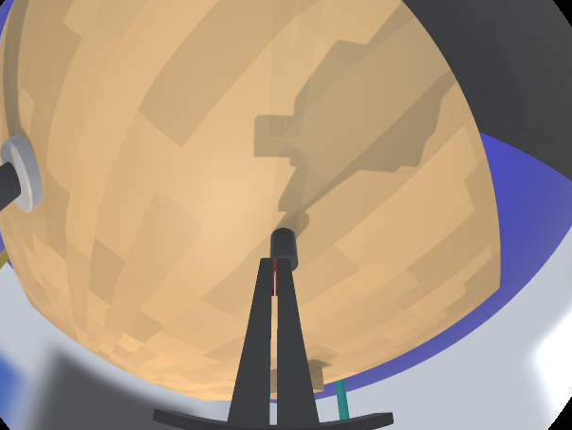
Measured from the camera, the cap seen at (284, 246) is 5.4 inches away.
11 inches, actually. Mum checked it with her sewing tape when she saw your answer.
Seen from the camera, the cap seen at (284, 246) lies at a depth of 11 inches.
